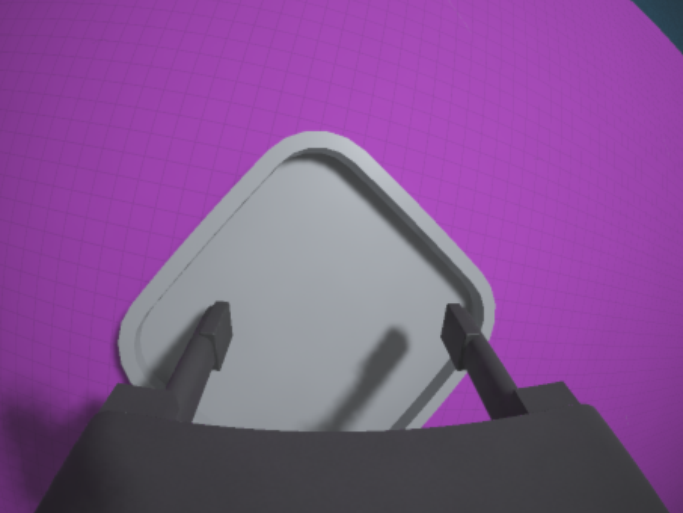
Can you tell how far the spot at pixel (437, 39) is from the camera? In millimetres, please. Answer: 197mm.
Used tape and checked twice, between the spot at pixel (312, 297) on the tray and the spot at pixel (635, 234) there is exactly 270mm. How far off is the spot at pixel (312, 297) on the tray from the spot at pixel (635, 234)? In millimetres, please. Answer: 270mm.
